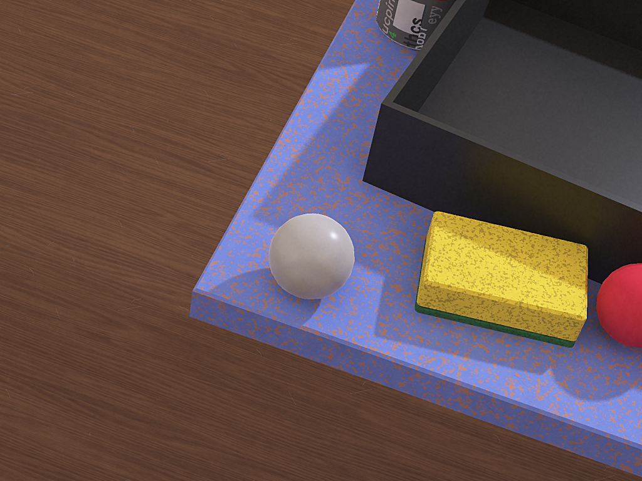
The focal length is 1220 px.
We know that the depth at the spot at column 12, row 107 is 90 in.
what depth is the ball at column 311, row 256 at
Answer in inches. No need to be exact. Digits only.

34

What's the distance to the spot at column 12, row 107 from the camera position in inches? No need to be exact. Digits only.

90

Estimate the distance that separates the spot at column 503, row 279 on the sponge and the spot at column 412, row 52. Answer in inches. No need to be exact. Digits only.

12

